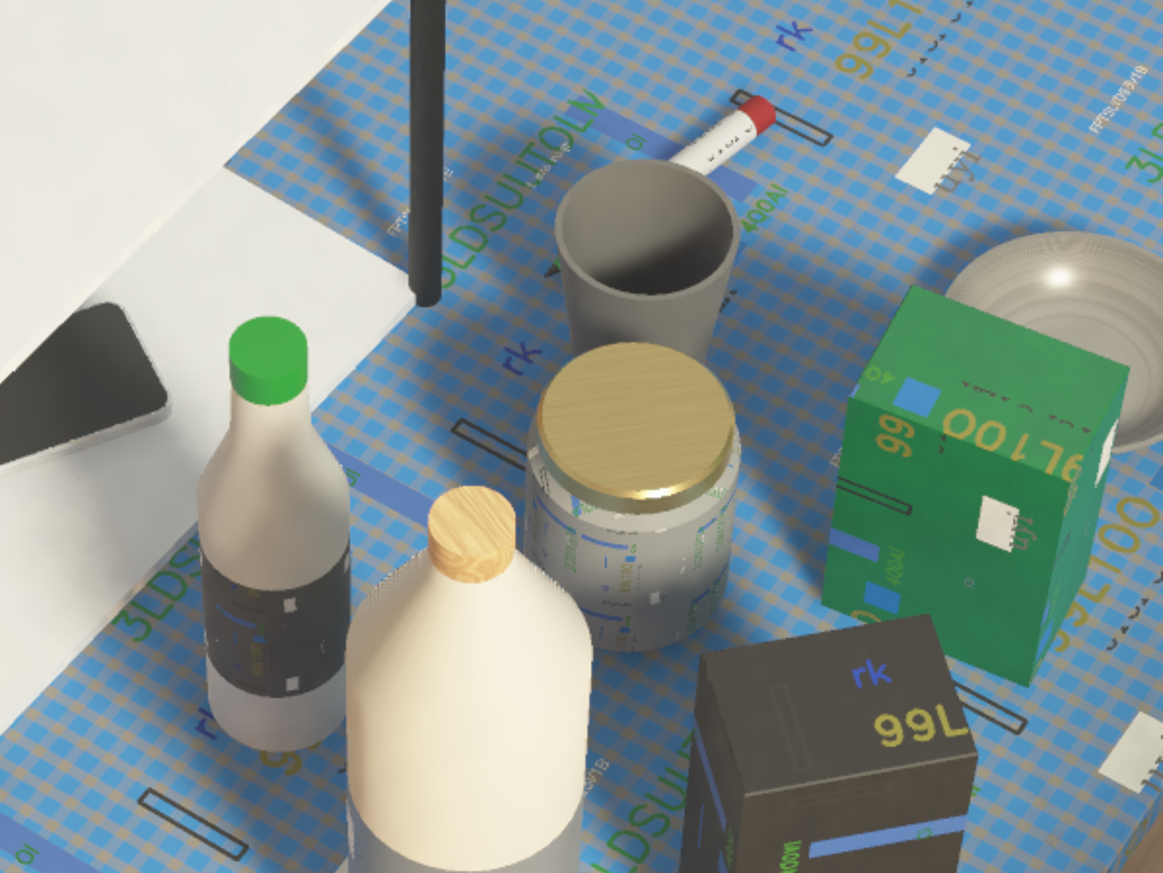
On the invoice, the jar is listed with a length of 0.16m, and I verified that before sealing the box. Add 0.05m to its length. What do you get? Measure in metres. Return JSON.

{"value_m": 0.21}

